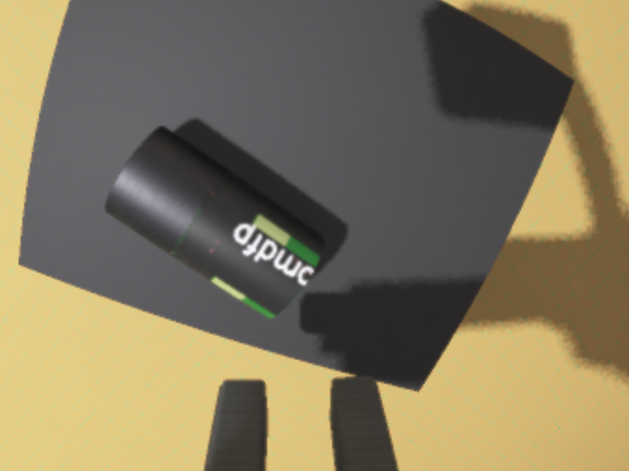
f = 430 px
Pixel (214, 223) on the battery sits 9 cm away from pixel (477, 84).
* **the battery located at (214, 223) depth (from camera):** 10 cm
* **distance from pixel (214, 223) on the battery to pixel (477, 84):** 9 cm
